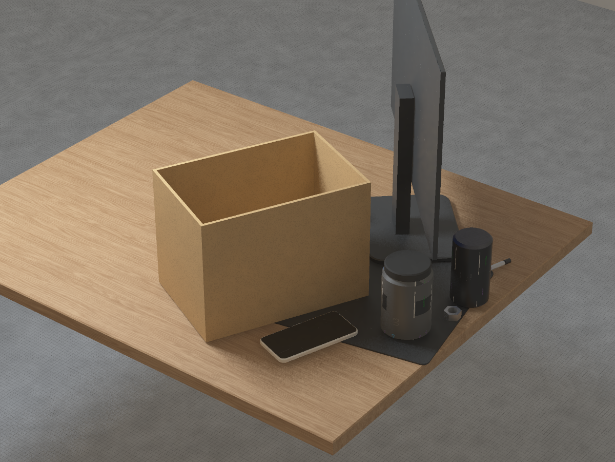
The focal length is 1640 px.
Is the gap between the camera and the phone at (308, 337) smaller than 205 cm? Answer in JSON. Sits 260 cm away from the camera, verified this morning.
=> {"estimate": false}
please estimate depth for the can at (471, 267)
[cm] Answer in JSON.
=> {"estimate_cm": 264}
